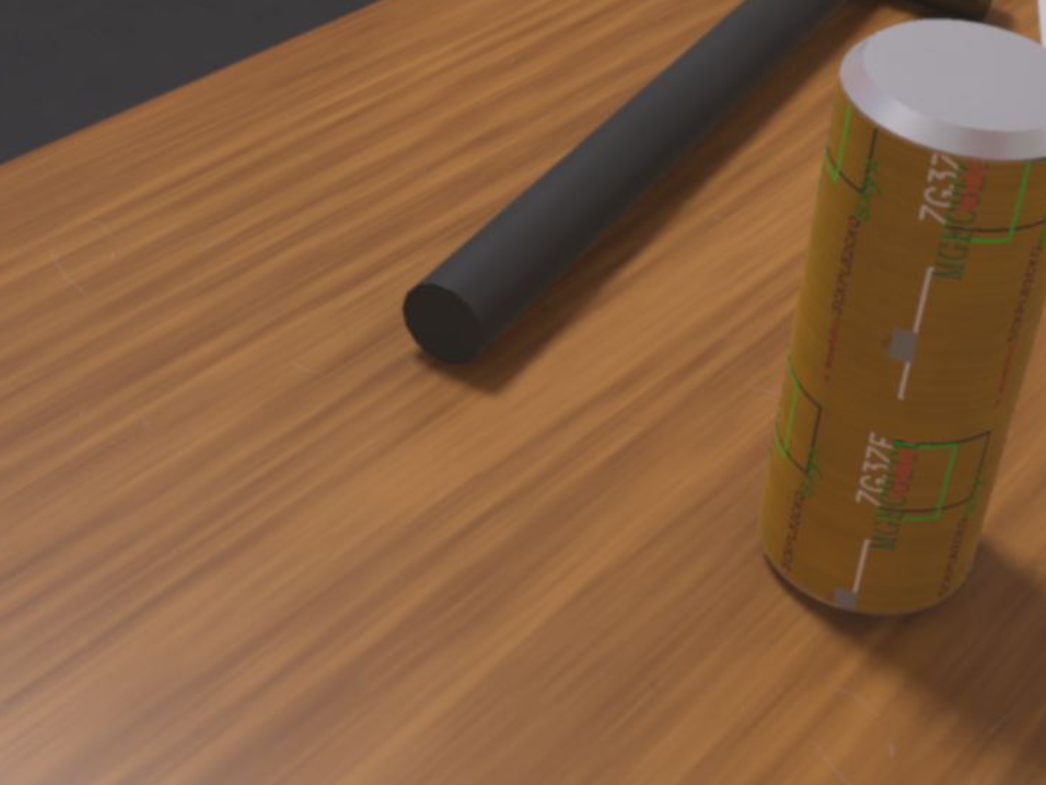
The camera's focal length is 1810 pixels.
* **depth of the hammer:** 56.5 cm
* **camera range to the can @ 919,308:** 36.9 cm
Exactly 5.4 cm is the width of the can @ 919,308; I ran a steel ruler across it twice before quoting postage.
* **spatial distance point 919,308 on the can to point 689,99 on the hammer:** 22.5 cm
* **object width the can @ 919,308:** 5.4 cm
